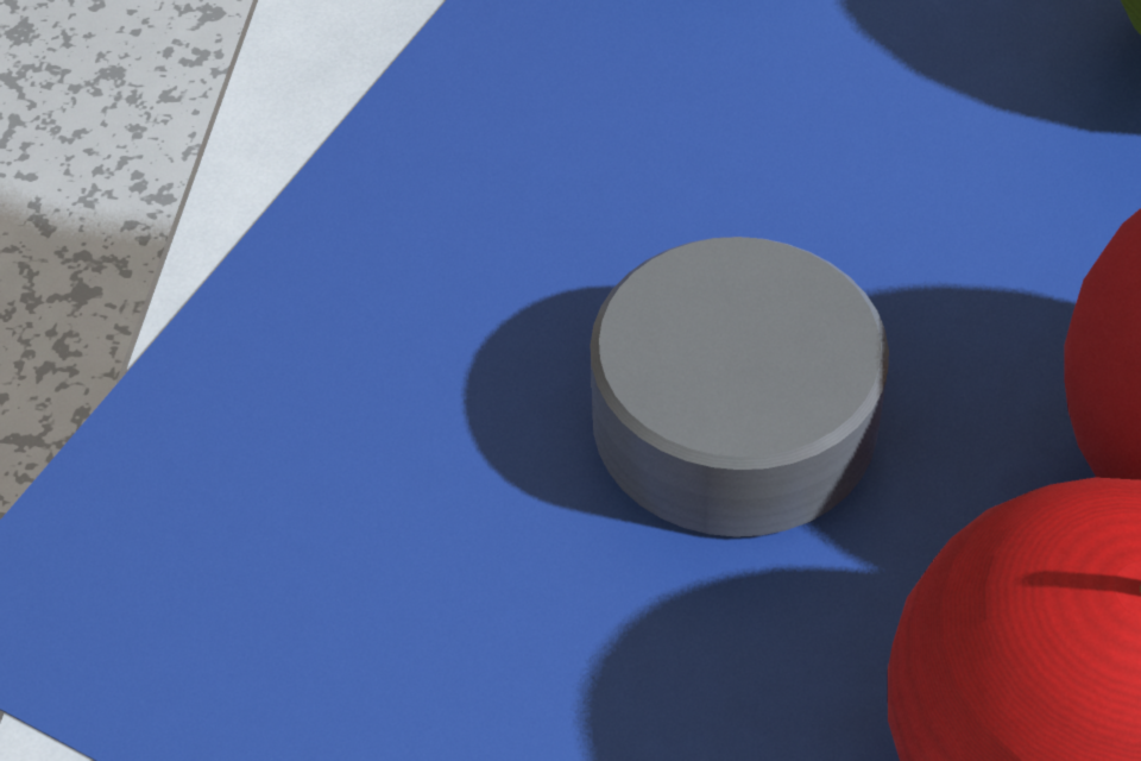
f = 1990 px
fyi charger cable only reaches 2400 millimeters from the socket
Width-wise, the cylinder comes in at 48 millimeters.
